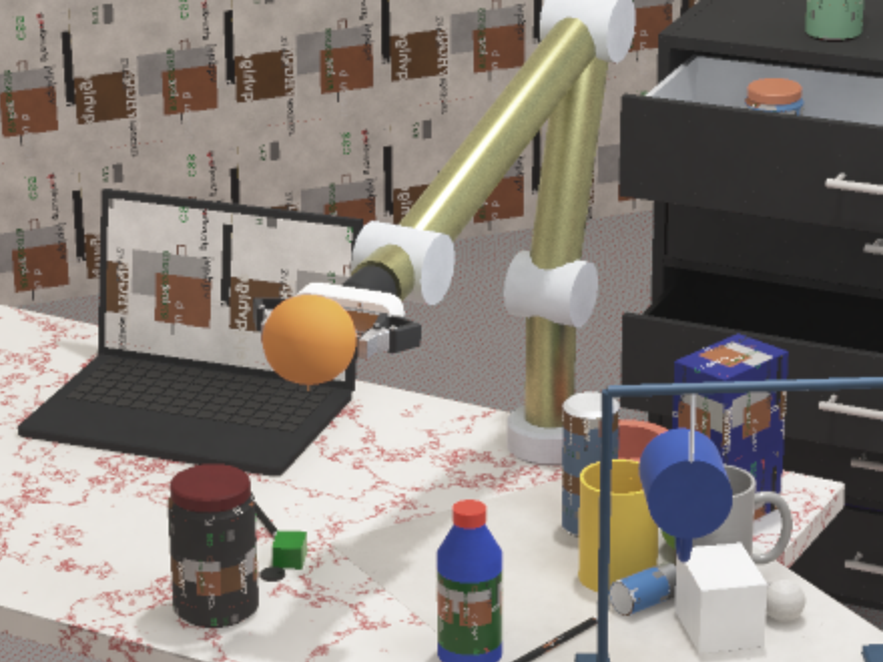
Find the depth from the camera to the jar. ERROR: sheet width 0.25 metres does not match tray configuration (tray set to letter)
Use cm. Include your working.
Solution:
Physical size ~ 14.8 cm
Edges: (208, 464), (217, 626)
Apparent size = sqrt((217 - 208)**2 + (626 - 464)**2) = 162 px
Focal length ~ 2860 px
Distance = focal length * physical size / apparent size = 2860 * 14.8 / 162 = 261.3 cm
